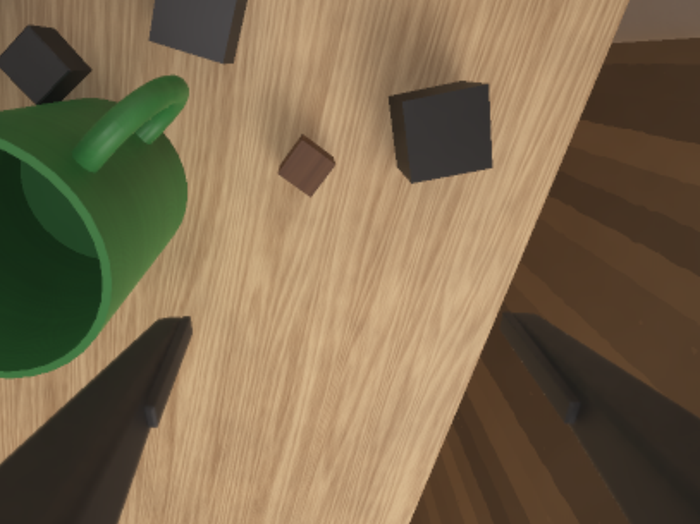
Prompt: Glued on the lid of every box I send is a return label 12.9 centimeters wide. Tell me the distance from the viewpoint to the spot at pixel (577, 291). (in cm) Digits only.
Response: 64.6

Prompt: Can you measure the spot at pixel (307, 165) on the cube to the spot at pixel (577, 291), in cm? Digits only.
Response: 53.7

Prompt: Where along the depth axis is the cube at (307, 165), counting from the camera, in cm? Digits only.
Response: 21.7

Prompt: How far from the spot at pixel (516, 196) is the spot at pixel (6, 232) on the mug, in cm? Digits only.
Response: 25.8

